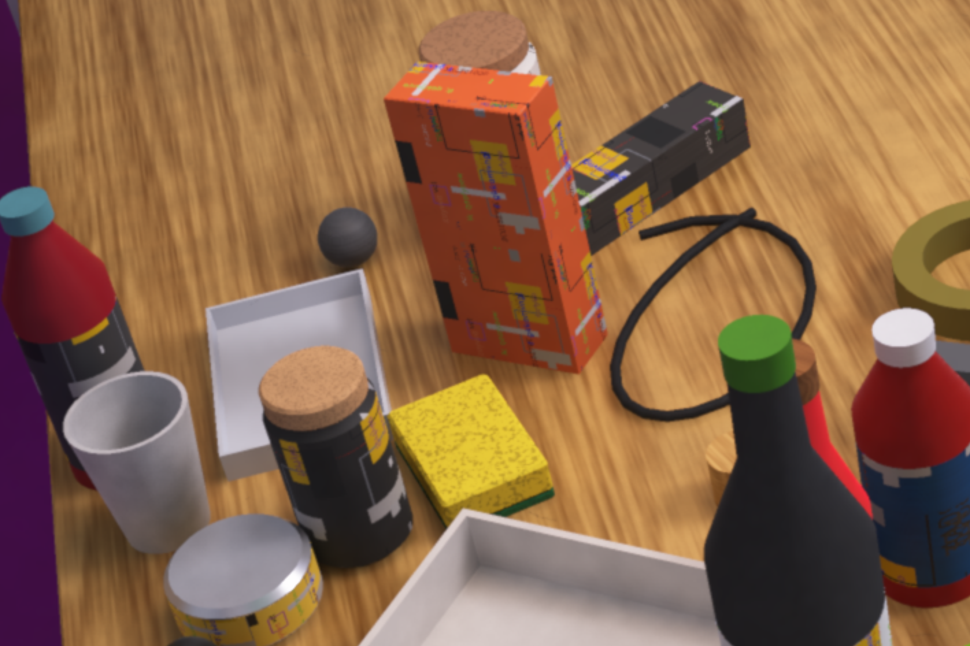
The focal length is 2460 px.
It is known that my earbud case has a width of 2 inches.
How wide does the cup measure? Measured across, the cup comes to 2.5 inches.
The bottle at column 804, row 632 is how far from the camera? In camera coordinates, the bottle at column 804, row 632 has a depth of 41.4 inches.
